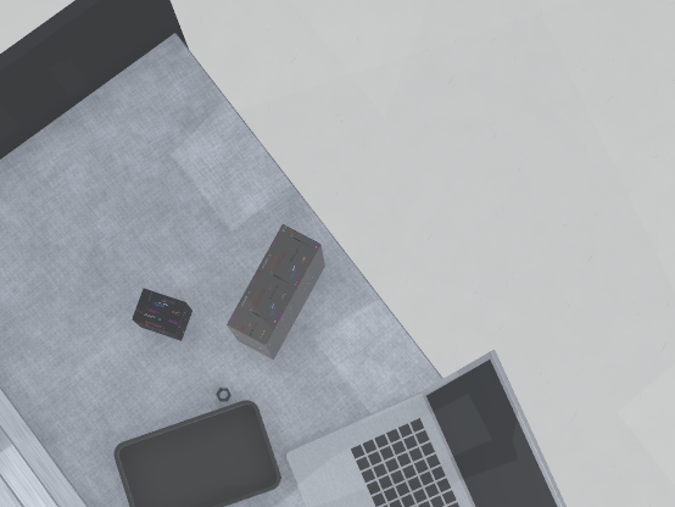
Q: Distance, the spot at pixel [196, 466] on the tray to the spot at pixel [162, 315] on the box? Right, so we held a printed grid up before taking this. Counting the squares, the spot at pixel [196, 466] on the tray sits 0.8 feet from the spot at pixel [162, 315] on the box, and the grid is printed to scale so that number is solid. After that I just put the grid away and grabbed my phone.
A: 0.8 feet
